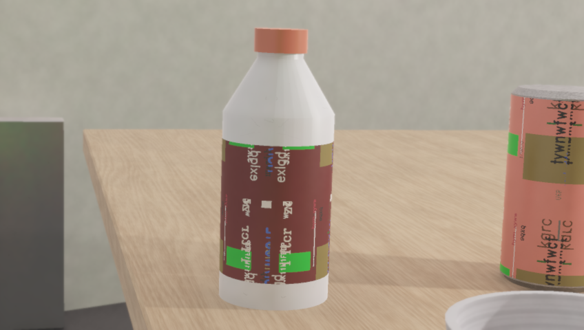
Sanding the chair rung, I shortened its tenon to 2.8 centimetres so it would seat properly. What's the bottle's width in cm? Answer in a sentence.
In reality, the bottle is 6 centimetres wide.

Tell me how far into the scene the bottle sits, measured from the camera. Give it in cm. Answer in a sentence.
The z-distance from the camera to the bottle is 55 centimetres.

